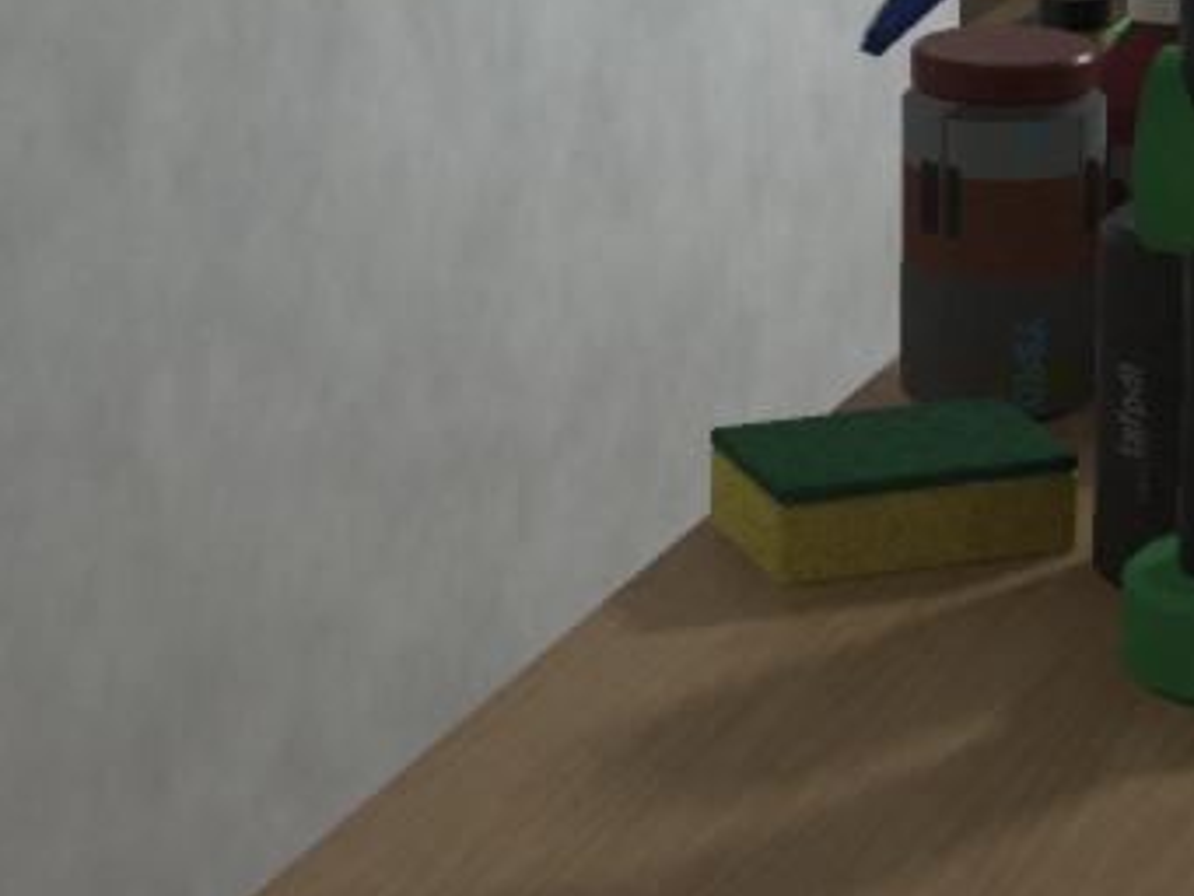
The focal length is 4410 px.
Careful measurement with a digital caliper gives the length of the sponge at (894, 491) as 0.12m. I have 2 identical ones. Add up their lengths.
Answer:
0.24m
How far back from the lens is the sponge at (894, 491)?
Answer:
1.43m
